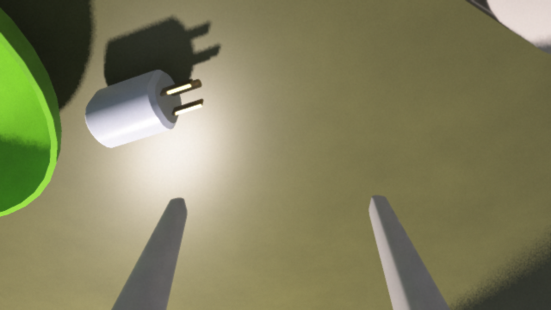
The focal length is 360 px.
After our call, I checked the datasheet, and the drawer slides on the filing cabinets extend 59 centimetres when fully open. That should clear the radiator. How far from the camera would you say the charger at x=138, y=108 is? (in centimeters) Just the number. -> 18.2
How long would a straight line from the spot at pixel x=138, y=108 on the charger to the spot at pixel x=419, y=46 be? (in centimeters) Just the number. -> 15.8
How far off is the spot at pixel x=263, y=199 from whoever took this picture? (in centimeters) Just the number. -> 27.8
